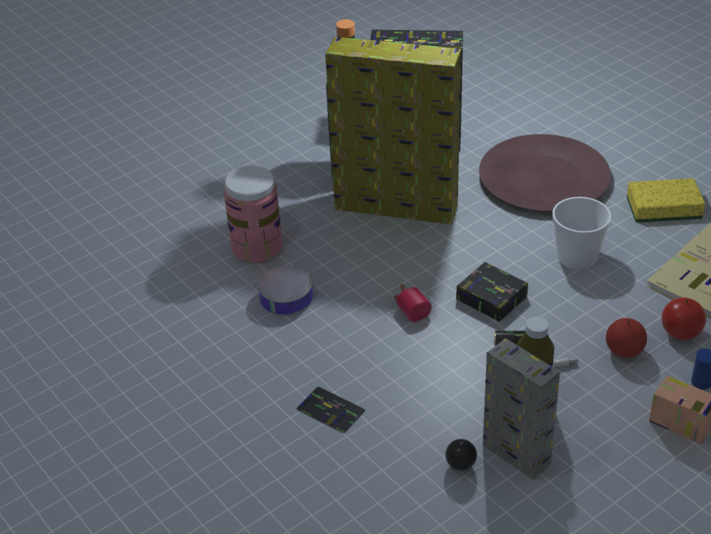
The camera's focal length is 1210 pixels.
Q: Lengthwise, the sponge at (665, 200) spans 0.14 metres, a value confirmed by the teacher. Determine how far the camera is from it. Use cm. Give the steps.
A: True size = 14.0 cm (from the question)
Edges: (629, 202), (703, 198)
Apparent size = sqrt((703 - 629)^2 + (202 - 198)^2) = 74 px
Distance = focal length * true size / apparent size = 1210 * 14.0 / 74 = 228.9 cm
